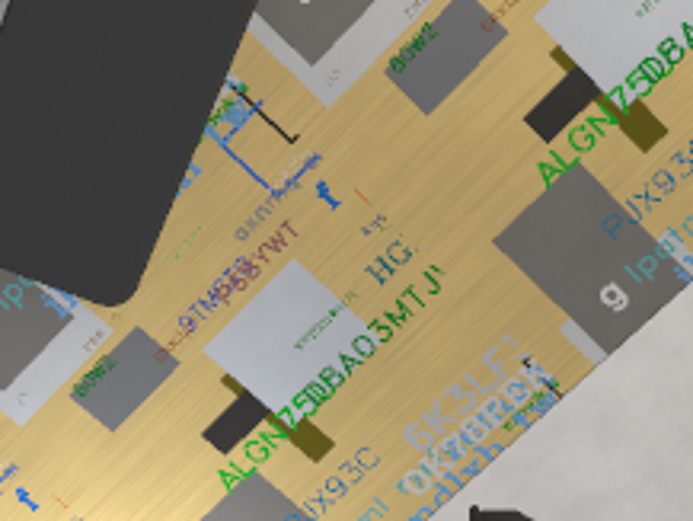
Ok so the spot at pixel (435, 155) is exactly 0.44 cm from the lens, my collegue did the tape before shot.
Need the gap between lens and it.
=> It looks closer to 0.44 m, so I'd double-check that 0.44 cm.
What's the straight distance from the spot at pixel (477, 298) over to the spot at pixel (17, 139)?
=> about 0.165 m
